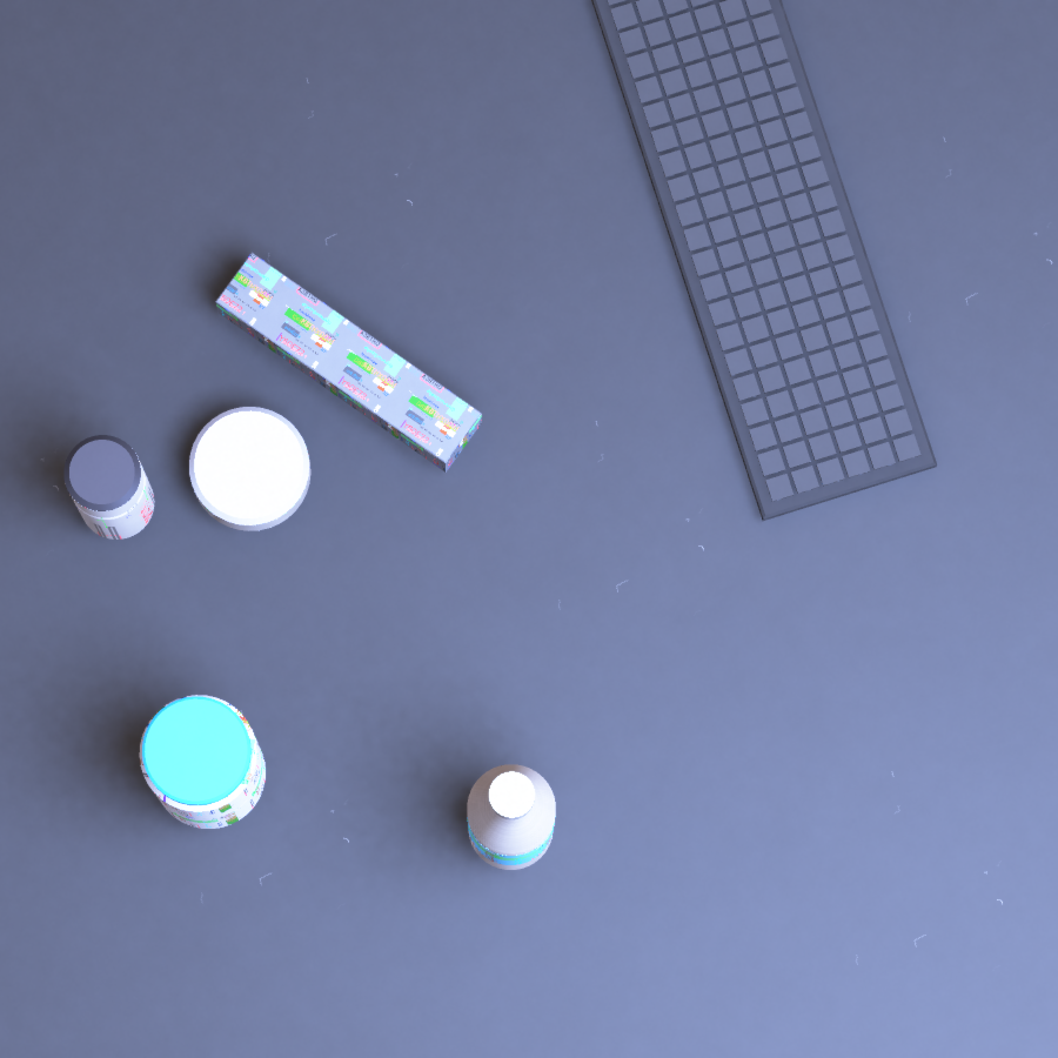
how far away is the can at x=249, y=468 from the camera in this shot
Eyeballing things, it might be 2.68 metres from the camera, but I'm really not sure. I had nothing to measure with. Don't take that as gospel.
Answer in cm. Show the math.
Actual span: about 8.5 cm
Opposite edges: (189, 469), (309, 469)
Apparent span = 309 - 189 = 120 px
Focal length: about 4640 px
Depth = focal length * actual span / apparent span = 4640 * 8.5 / 120 = 328.7 cm
